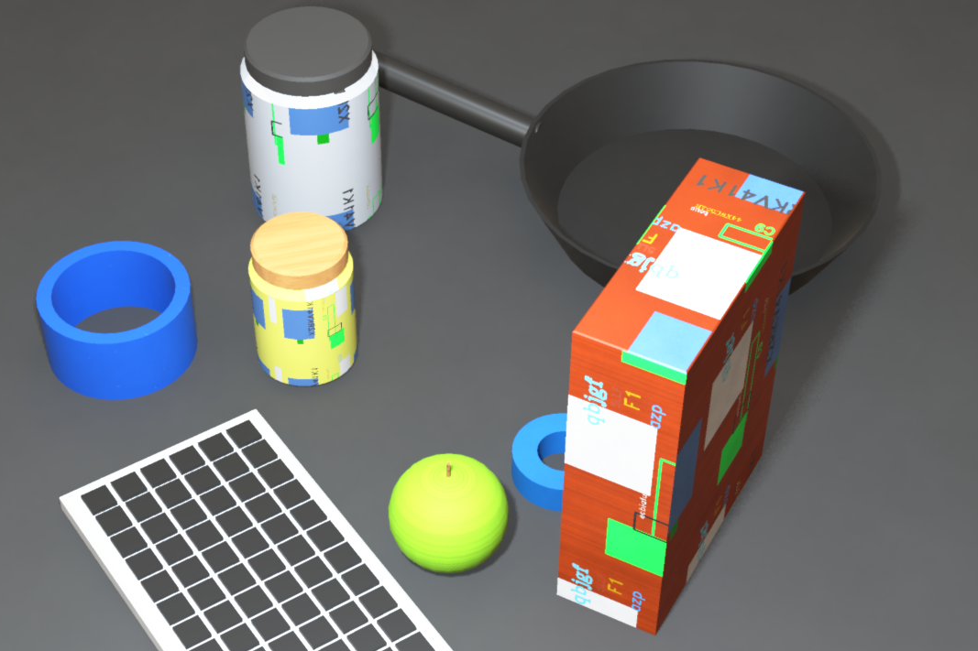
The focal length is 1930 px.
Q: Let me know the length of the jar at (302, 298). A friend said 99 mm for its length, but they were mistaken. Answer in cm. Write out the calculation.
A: Depth ≈ 117.7 cm
Edge pixels: (295, 213), (312, 385)
Size in the image = √((312 - 295)² + (385 - 213)²) = 173 px
Physical size = depth · size in the image / focal length = 117.7 · 173 / 1930 = 10.6 cm
